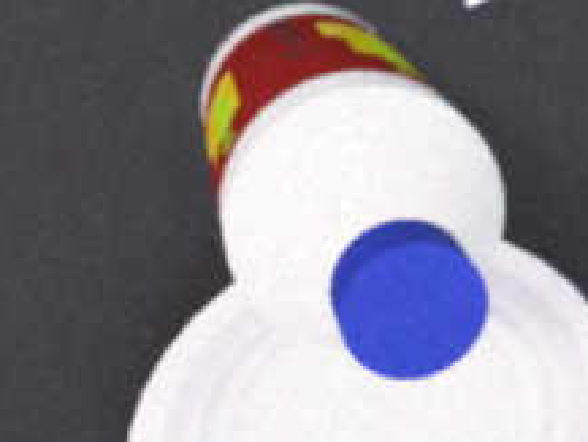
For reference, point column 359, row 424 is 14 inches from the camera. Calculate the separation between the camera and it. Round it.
14 inches

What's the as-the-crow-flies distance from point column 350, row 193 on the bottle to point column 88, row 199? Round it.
6 inches

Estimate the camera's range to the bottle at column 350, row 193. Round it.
8 inches

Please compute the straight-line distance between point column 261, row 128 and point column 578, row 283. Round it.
7 inches

